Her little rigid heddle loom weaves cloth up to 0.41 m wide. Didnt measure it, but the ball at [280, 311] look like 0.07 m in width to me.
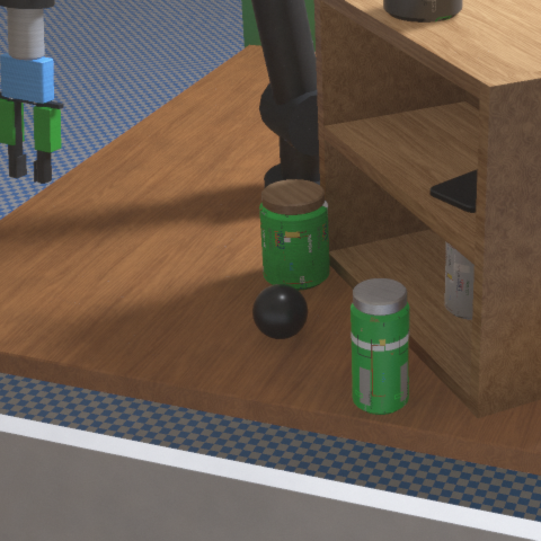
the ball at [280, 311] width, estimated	0.06 m
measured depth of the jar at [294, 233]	1.46 m
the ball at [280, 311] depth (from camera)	1.36 m
